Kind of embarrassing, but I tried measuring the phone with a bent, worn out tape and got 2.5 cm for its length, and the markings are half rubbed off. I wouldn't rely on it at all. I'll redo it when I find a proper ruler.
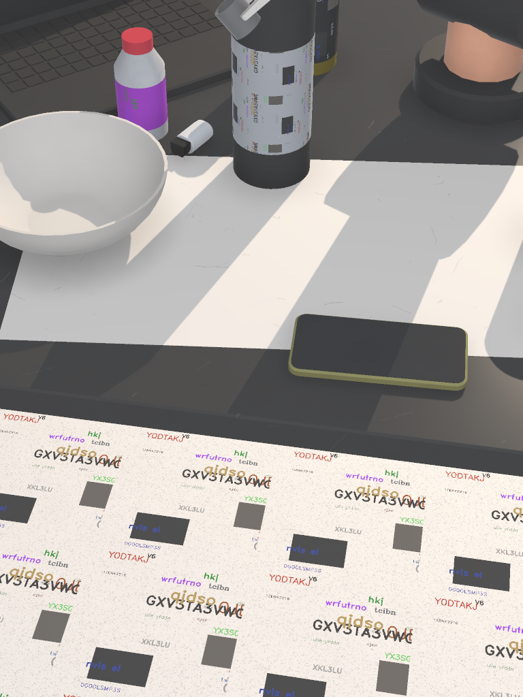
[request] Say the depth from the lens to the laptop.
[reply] About 137.5 cm
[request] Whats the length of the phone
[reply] About 14.6 cm
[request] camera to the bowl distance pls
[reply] About 120.5 cm
